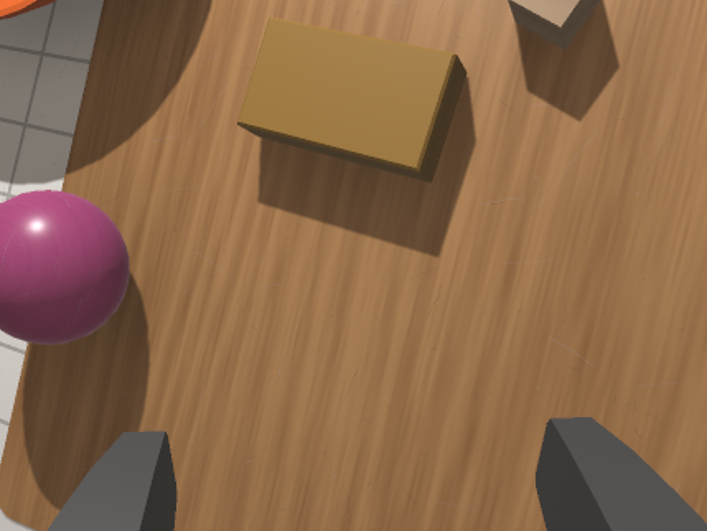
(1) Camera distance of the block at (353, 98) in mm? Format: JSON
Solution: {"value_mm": 297}
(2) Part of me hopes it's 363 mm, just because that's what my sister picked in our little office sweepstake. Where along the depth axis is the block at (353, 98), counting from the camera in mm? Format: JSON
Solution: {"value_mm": 297}
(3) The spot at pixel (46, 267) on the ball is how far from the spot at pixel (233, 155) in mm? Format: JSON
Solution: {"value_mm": 94}
